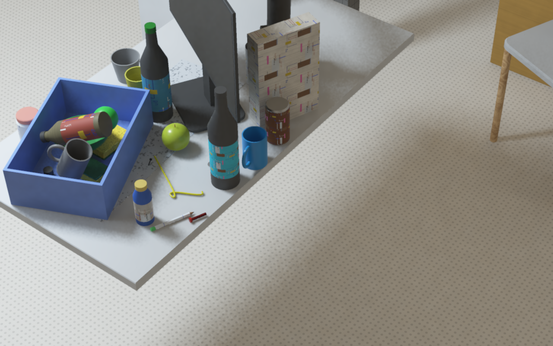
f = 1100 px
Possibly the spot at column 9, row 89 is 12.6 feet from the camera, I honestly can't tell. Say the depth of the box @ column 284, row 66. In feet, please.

9.5 feet

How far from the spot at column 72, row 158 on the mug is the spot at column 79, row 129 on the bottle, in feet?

0.3 feet

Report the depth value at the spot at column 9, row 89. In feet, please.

14.6 feet

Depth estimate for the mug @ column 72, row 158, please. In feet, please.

9 feet

